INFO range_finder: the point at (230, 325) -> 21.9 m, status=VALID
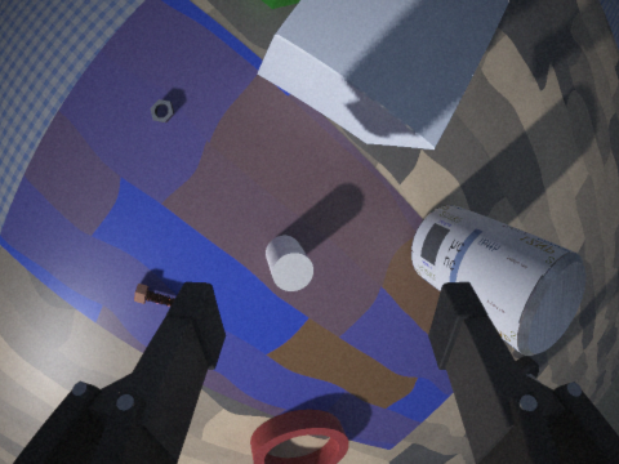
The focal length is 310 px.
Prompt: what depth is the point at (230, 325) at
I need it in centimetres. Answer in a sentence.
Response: About 21.9 cm, going by the photo. Is 21.9 m a typo?

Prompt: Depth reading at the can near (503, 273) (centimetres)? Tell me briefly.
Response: Roughly 14.6 cm.

